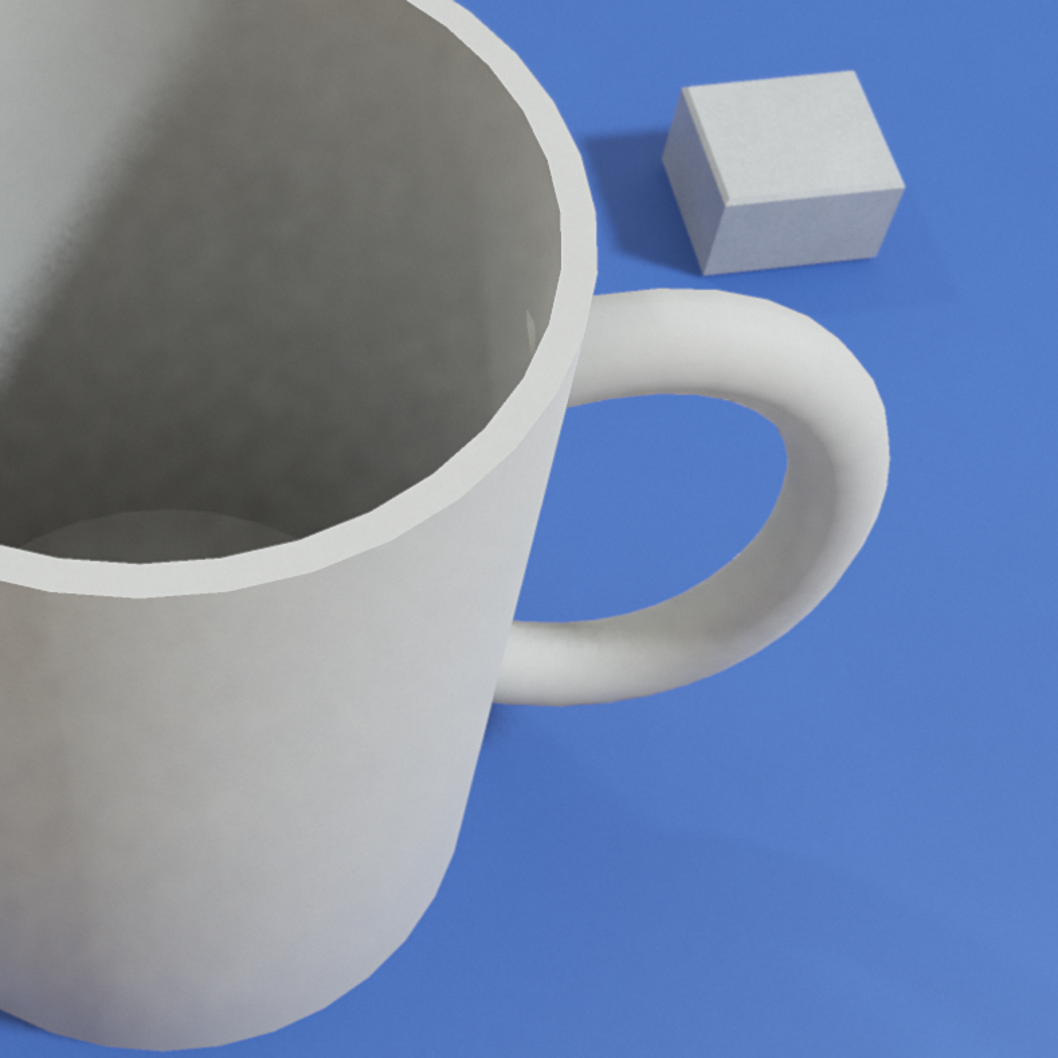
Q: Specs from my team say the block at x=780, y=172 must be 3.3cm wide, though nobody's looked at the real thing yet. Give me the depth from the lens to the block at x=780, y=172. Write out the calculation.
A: True span ≈ 3.2 cm
Opposite edges: (671, 183), (892, 160)
Apparent span = √((892 − 671)² + (183 − 160)²) = 222 px
Focal length ≈ 2020 px
Distance = focal length × true span / apparent span = 2020 × 3.2 / 222 = 29.1 cm
